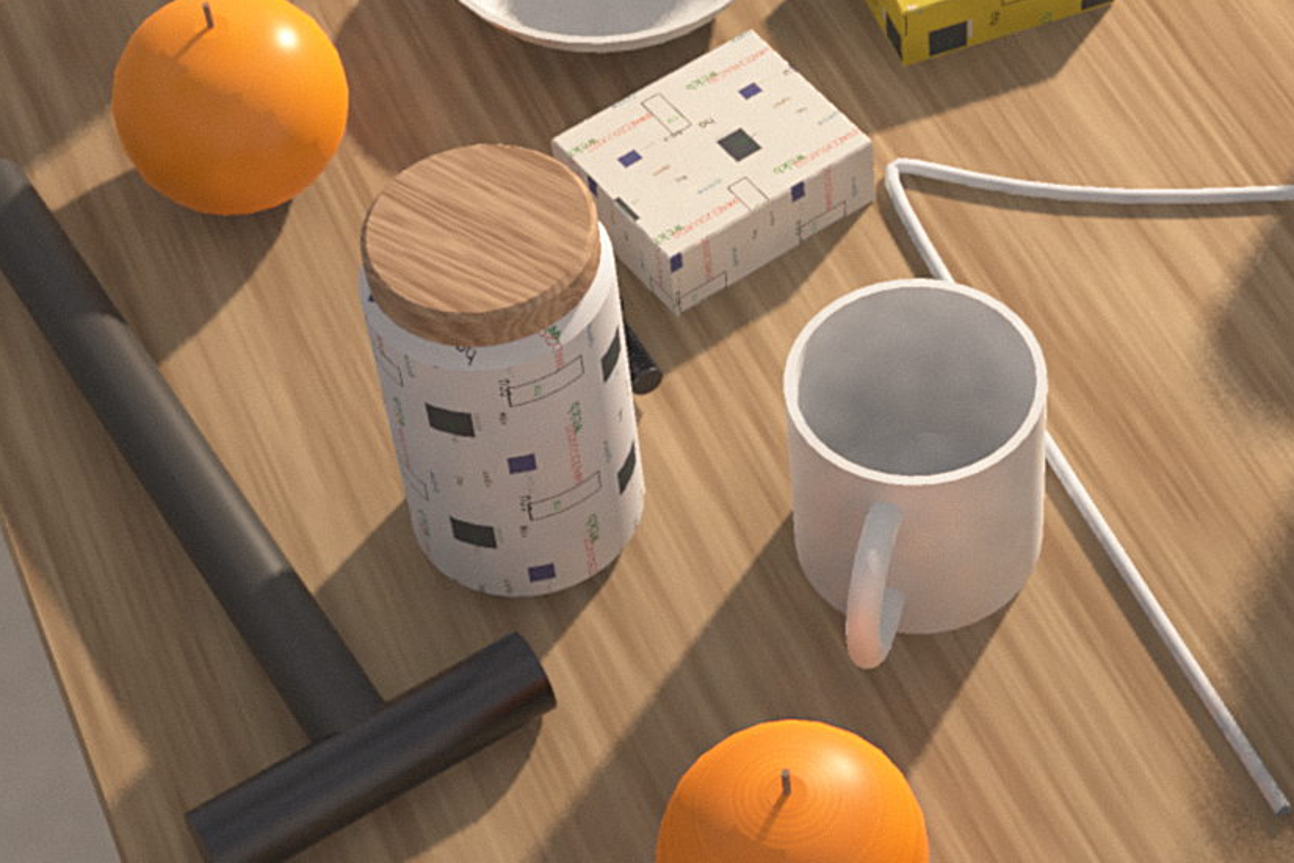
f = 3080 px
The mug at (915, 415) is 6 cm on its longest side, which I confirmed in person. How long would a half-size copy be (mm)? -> 30 mm.
